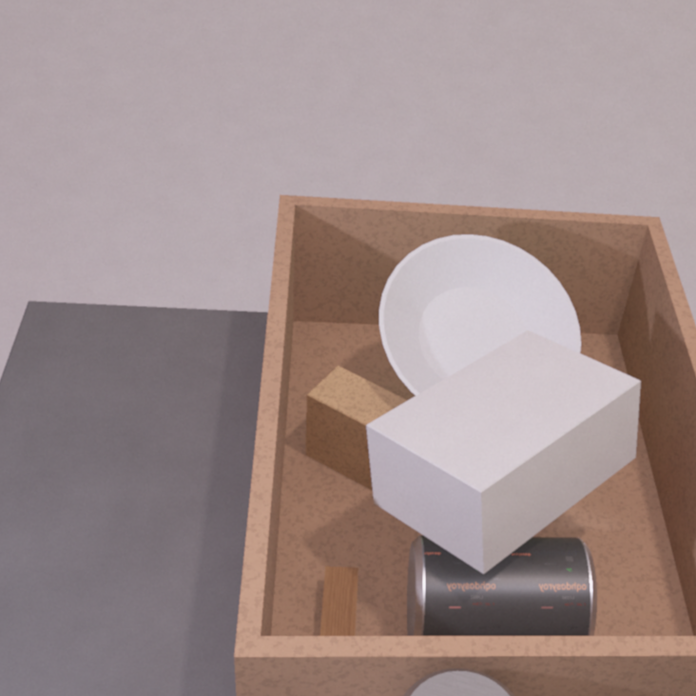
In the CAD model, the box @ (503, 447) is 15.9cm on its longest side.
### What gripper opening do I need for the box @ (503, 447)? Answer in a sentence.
The true width of the box @ (503, 447) is 10.9cm.

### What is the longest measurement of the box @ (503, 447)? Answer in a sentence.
The true length of the box @ (503, 447), not its pixel size, is 15.9cm.

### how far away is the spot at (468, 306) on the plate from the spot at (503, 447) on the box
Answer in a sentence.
The straight-line distance between the spot at (503, 447) on the box and the spot at (468, 306) on the plate is 19.7cm.

